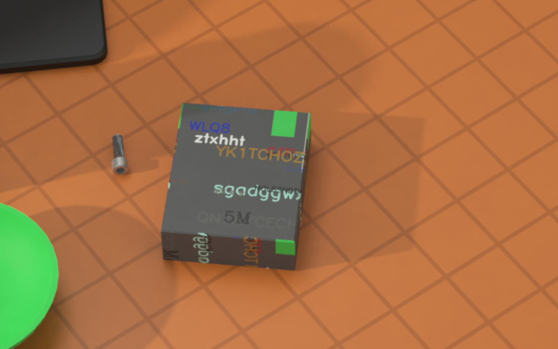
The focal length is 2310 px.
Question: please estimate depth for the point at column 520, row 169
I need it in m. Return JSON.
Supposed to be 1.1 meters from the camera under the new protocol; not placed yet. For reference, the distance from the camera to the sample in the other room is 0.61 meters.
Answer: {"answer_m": 1.28}

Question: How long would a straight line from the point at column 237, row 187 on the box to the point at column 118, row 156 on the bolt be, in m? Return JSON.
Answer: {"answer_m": 0.08}

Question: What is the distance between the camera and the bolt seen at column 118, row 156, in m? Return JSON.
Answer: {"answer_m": 1.28}

